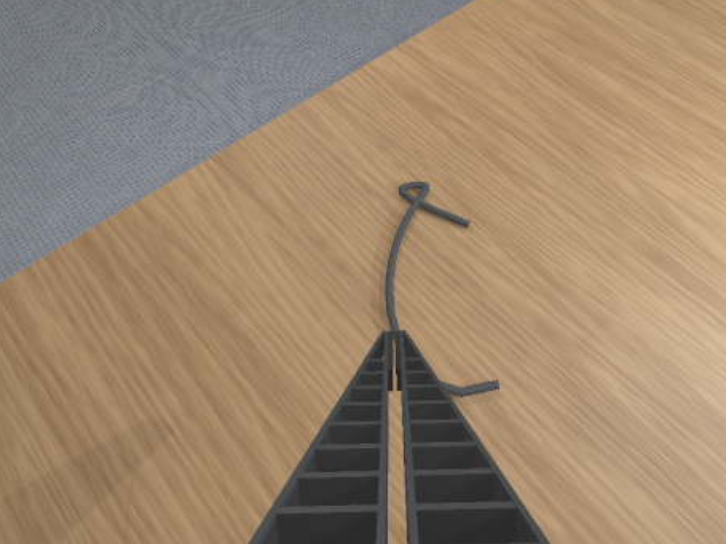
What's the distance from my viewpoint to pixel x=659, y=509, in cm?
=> 22.3 centimetres
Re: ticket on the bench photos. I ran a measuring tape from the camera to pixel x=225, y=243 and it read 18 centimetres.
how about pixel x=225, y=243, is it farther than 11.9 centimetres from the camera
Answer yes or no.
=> yes
